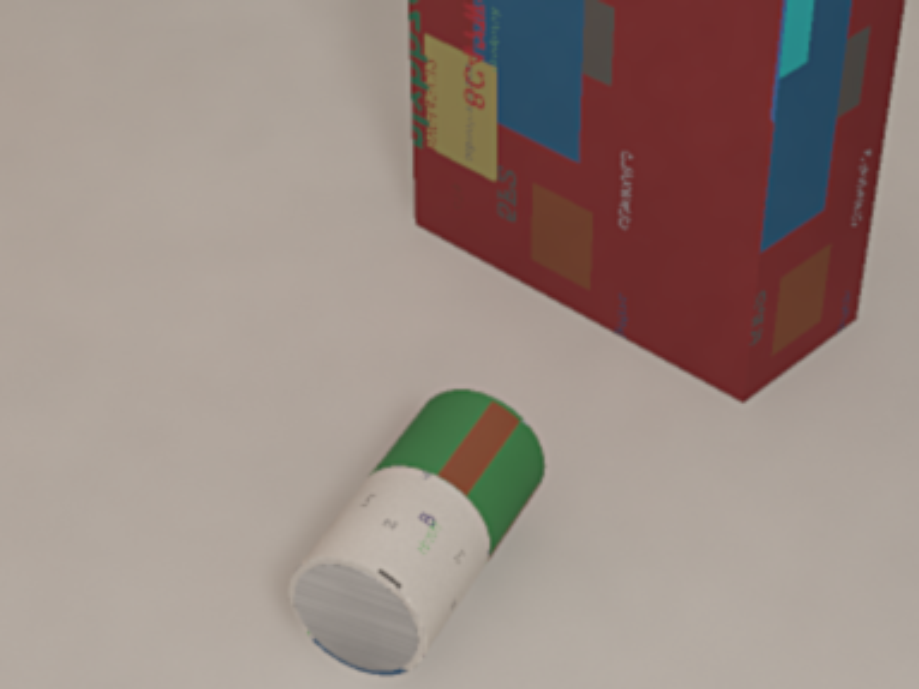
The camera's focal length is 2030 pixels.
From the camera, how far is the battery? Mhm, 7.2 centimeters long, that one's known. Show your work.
Actual size: about 7.2 cm (given)
Edge pixels: (330, 652), (512, 408)
Apparent size = sqrt((512 - 330)^2 + (652 - 408)^2) = 304 px
Depth = focal length * actual size / apparent size = 2030 * 7.2 / 304 = 48.1 cm
